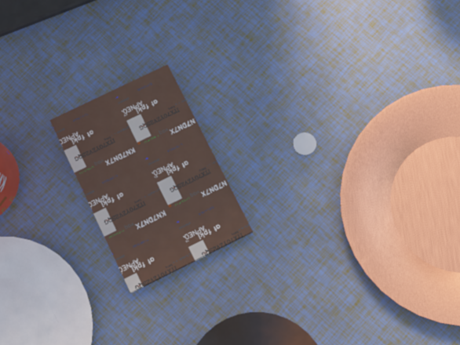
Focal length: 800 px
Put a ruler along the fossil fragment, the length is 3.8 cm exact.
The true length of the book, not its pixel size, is 18 cm.
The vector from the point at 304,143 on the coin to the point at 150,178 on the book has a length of 15 cm.
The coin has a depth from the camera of 75 cm.
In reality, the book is 12 cm wide.
